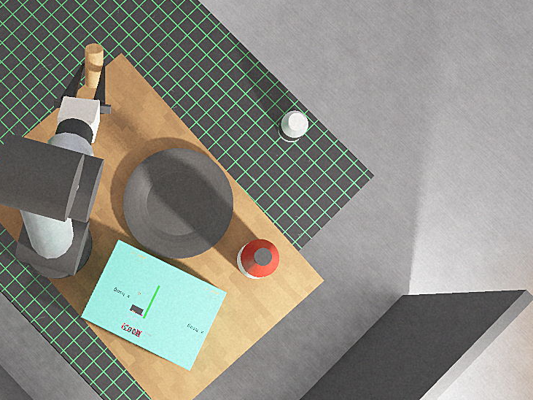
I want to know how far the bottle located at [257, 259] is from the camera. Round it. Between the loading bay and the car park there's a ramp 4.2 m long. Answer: Roughly 2.2 m
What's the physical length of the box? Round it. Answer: Roughly 0.2 m
